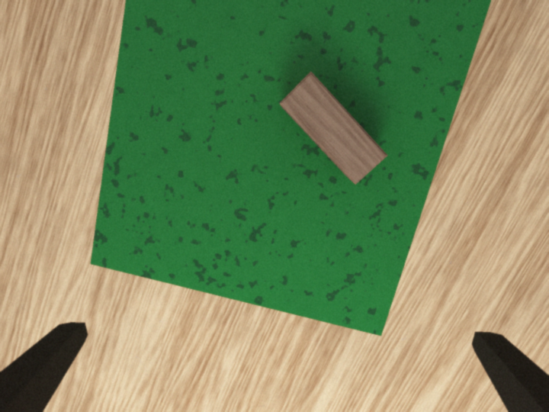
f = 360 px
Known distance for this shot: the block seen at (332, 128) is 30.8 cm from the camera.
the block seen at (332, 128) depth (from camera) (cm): 30.8
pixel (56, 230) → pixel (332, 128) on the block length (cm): 32
